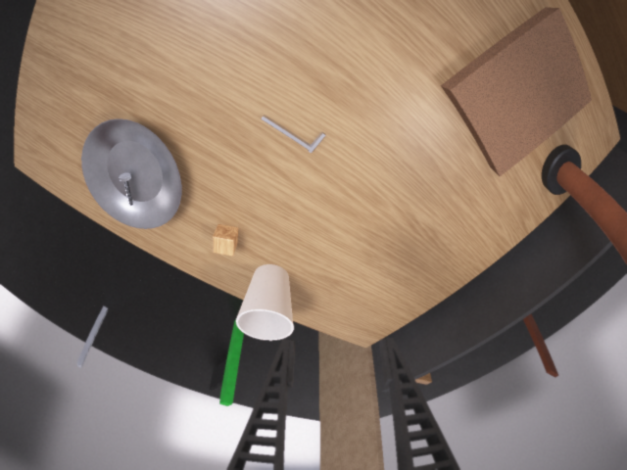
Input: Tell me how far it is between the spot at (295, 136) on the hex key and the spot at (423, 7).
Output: 22.6 cm.
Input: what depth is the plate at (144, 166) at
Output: 35 cm.
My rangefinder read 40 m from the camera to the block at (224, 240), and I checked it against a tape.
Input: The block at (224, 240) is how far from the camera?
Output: I think there's been a mix-up: it looks like 40 cm, not 40 m.
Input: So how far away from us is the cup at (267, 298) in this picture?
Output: 40.9 cm.
